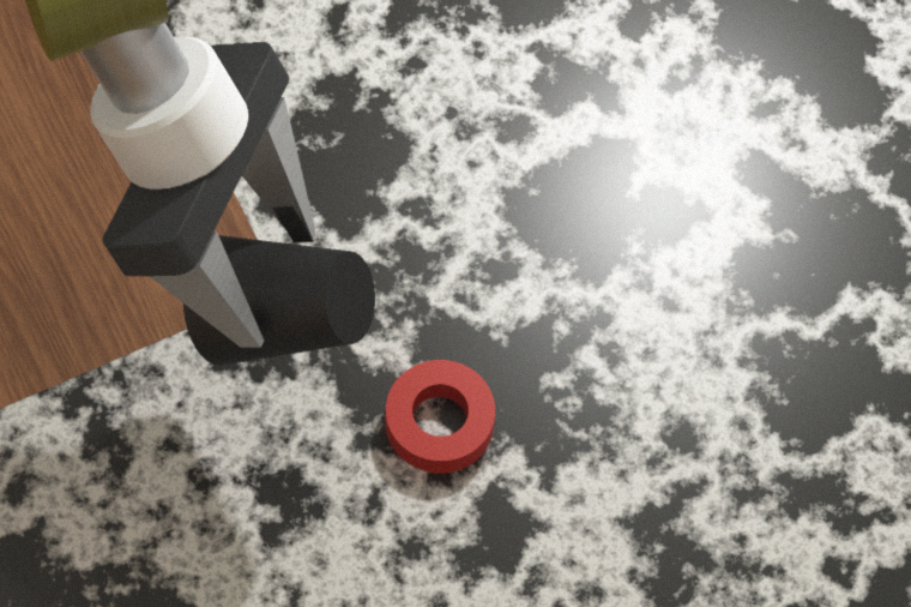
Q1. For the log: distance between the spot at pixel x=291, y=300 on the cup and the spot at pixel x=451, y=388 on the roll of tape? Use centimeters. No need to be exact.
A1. 16

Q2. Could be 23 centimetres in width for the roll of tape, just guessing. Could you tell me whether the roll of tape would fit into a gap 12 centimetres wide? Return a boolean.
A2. True

